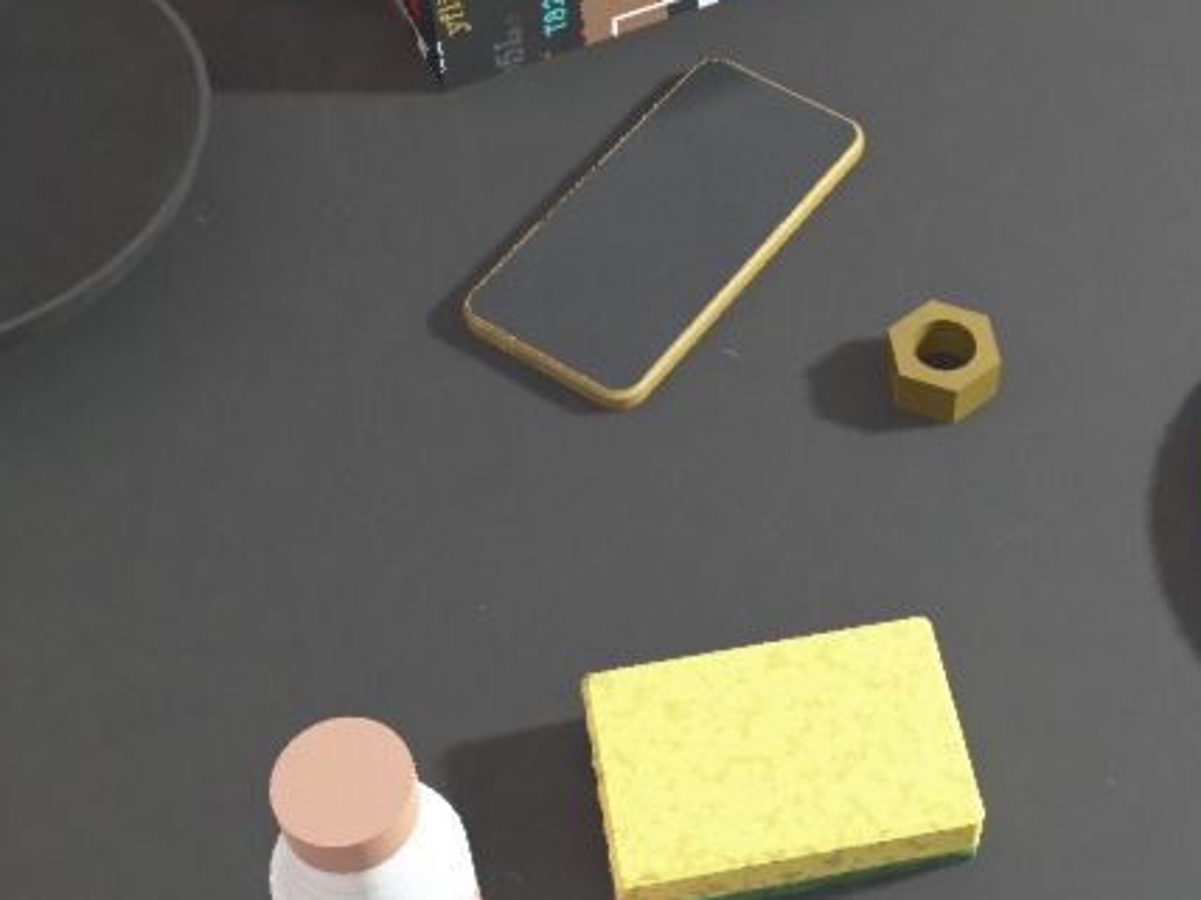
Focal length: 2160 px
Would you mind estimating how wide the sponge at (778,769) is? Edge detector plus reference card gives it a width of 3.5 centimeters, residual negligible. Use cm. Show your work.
Actual size ≈ 3.5 cm, as given
So the width is 3.5 cm.
